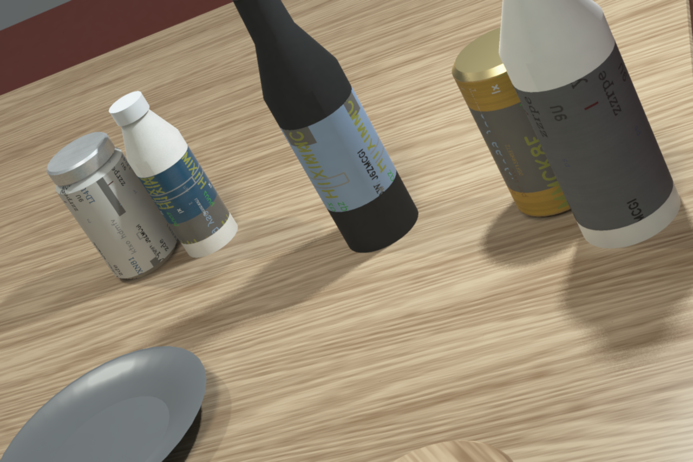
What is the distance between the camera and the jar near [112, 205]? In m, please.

1.082

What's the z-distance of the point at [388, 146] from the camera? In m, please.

1.105

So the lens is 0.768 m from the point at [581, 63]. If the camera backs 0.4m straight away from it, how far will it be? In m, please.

1.168

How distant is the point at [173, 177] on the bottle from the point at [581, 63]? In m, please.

0.408

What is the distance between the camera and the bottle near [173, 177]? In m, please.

1.06

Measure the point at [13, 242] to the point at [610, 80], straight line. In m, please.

0.74

